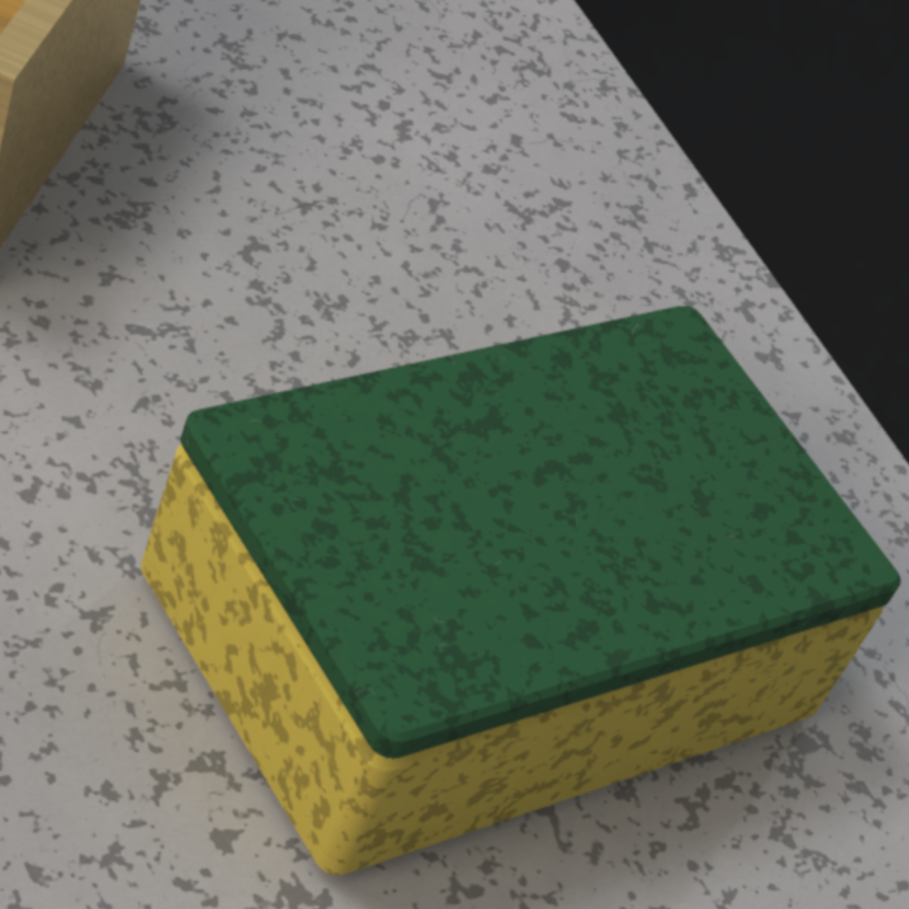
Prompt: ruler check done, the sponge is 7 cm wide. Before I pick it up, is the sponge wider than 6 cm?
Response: Yes.

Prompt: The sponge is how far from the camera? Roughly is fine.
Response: It's 37 cm away.

